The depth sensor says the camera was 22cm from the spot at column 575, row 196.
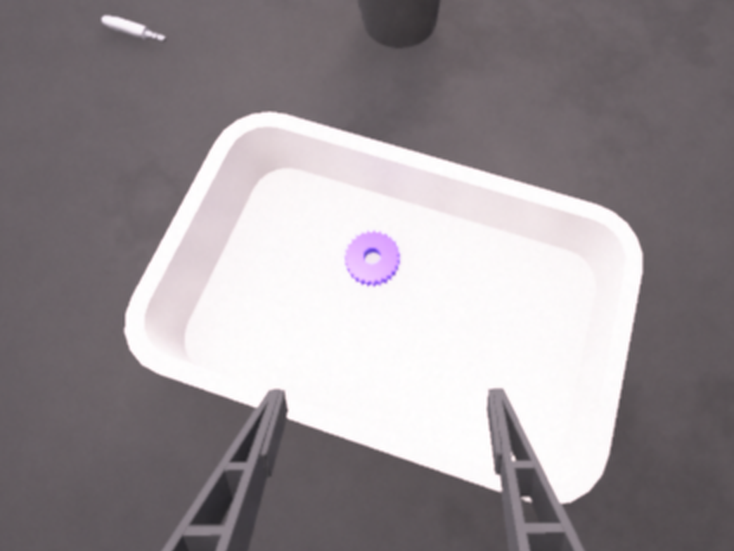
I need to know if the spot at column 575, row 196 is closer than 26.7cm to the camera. Yes
